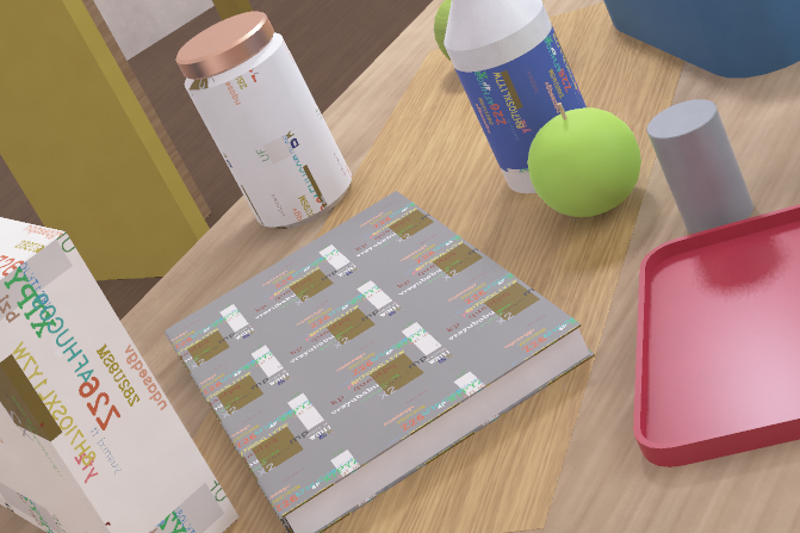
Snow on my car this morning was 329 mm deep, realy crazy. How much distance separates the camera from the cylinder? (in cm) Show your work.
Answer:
Physical size ≈ 3.7 cm
Edge pixels: (666, 178), (734, 152)
Apparent size = √((734 − 666)² + (178 − 152)²) = 73 px
Focal length ≈ 1460 px
Depth = focal length × physical size / apparent size = 1460 × 3.7 / 73 = 74.0 cm
